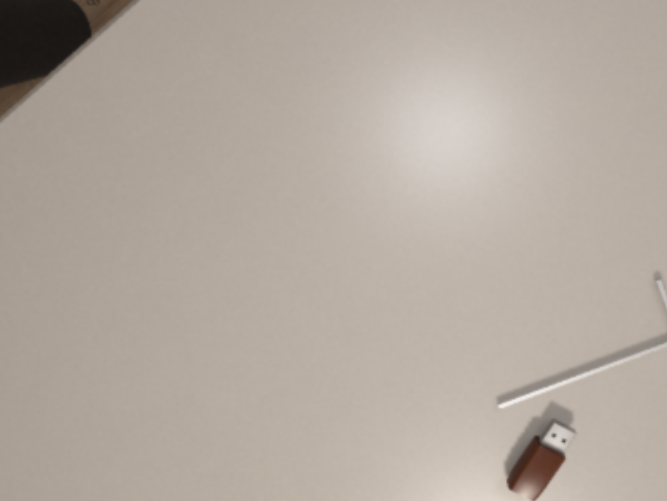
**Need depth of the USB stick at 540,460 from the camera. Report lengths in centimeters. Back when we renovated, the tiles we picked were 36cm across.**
39.2cm

